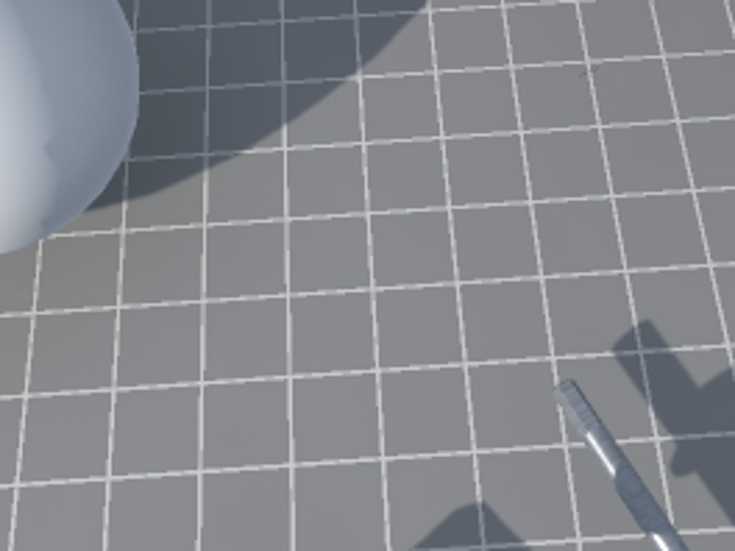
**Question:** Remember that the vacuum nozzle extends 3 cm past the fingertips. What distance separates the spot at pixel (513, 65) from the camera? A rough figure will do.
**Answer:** Roughly 23 cm from the viewpoint.

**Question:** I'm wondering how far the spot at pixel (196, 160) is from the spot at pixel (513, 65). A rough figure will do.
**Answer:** It comes to 7 cm.

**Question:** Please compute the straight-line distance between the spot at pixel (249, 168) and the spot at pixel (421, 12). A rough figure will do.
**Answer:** I get 6 cm.

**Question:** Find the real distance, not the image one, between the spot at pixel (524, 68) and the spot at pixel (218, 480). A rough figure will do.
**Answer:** It's about 11 cm.

